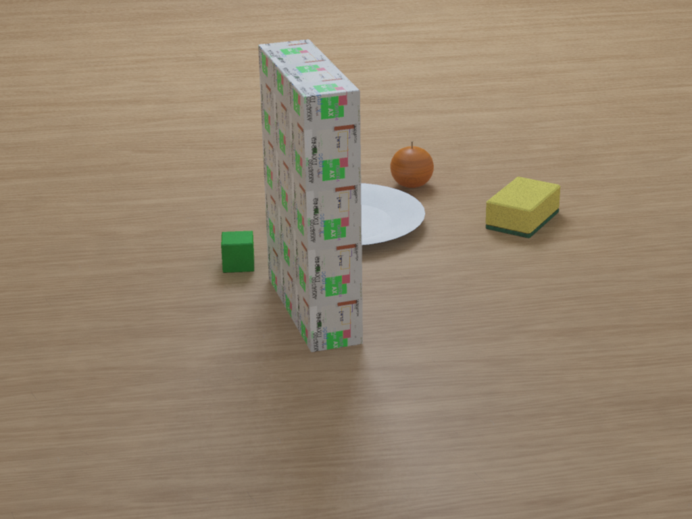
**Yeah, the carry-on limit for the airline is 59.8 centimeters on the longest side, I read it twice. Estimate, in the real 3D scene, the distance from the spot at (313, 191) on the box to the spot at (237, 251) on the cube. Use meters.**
0.28 m

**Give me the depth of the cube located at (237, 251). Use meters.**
1.65 m

